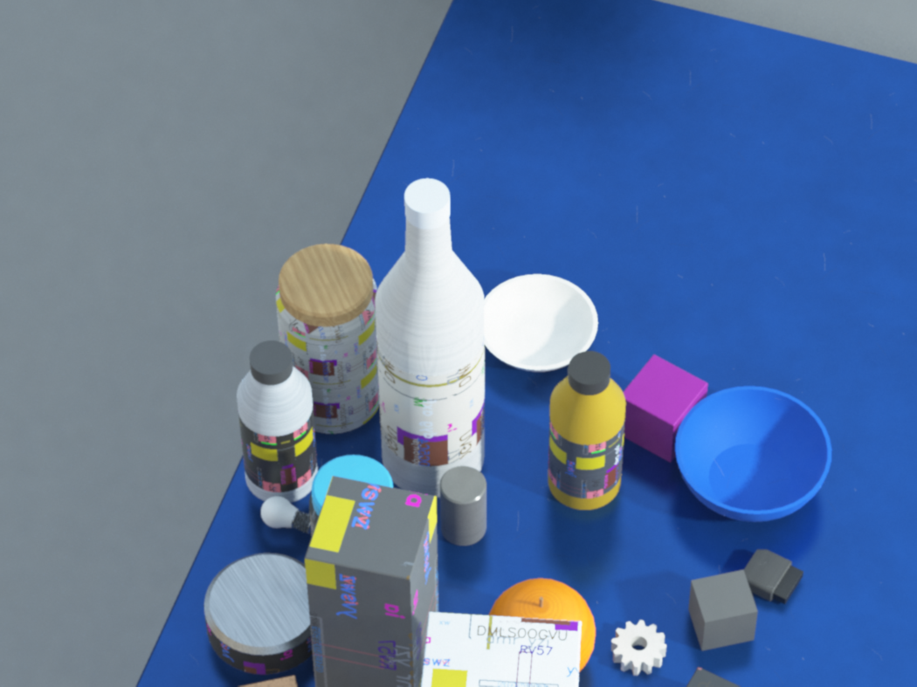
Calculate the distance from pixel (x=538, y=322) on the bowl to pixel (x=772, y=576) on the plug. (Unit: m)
0.29 meters
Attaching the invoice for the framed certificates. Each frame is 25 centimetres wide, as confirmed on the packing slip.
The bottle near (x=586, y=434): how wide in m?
0.05 meters
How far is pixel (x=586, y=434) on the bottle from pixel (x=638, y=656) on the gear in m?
0.16 meters
